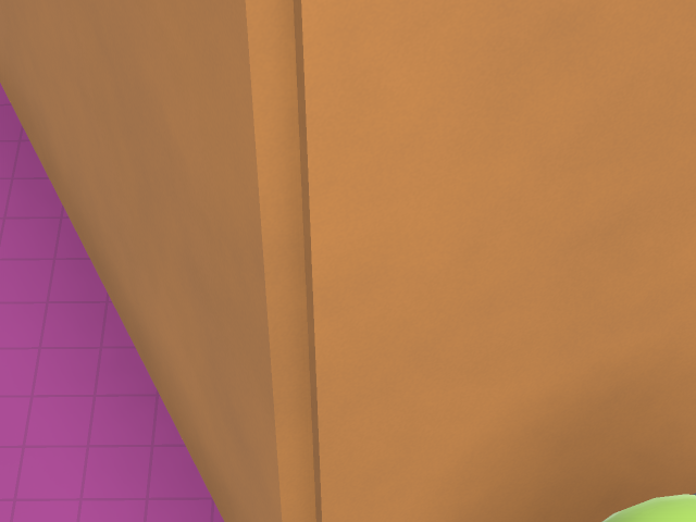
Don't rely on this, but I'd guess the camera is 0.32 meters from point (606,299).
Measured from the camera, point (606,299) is 0.38 meters away.
